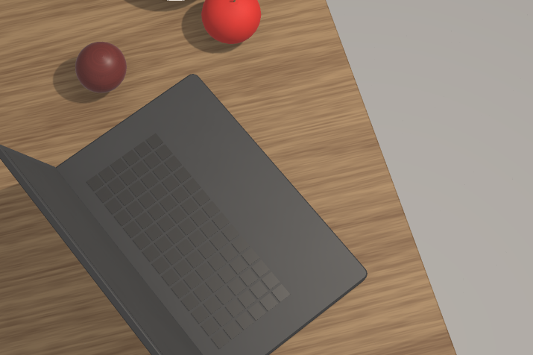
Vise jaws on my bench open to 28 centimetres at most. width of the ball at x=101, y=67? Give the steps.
Distance ≈ 164.6 cm
Opposite edges: (75, 67), (126, 67)
Size in the image = 126 - 75 = 51 px
Focal length ≈ 1290 px
Real size = distance × size in the image / focal length = 164.6 × 51 / 1290 = 6.5 cm
